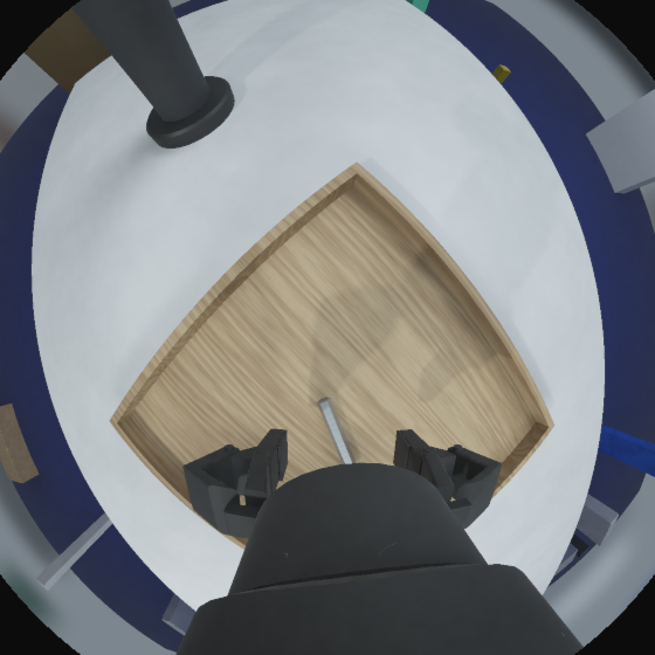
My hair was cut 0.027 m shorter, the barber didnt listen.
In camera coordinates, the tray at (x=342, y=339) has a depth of 0.171 m.
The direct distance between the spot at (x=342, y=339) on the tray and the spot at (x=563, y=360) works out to 0.235 m.
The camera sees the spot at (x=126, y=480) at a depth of 0.171 m.
